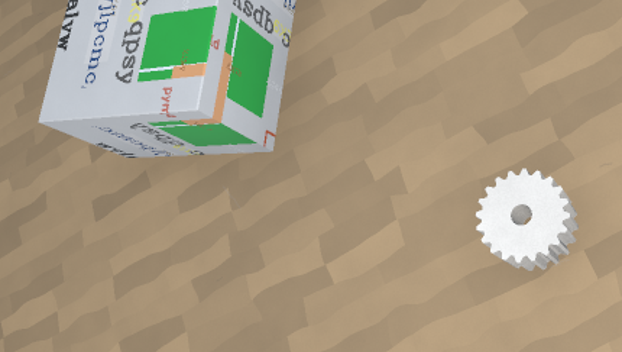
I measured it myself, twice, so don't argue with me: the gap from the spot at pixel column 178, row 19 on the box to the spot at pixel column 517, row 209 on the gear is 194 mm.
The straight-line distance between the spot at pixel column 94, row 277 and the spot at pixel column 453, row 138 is 232 mm.
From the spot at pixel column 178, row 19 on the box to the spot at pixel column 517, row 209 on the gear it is 194 mm.
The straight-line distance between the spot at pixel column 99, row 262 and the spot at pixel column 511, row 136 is 257 mm.
